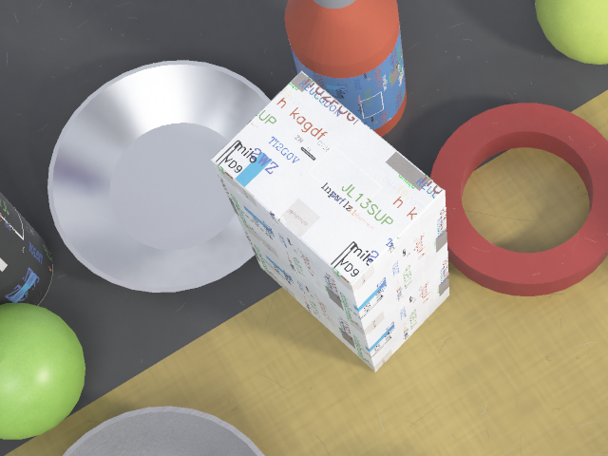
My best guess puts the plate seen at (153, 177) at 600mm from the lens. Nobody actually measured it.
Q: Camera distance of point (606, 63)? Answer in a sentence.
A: The distance between the lens and point (606, 63) is 784mm.
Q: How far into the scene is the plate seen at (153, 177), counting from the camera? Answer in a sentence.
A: Measured from the camera, the plate seen at (153, 177) is 815mm away.
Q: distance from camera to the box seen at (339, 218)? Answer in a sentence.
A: The box seen at (339, 218) sits 615mm from the camera.
